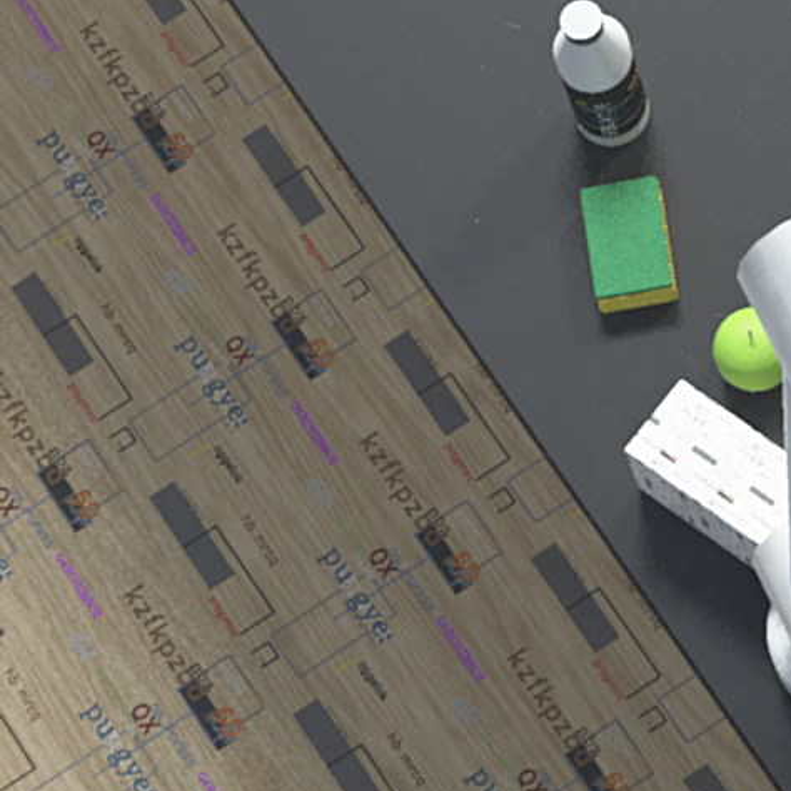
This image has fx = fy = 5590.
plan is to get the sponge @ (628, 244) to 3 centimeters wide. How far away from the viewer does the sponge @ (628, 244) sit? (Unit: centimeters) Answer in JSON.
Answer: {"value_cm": 410}
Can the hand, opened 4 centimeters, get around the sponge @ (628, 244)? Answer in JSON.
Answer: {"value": false}
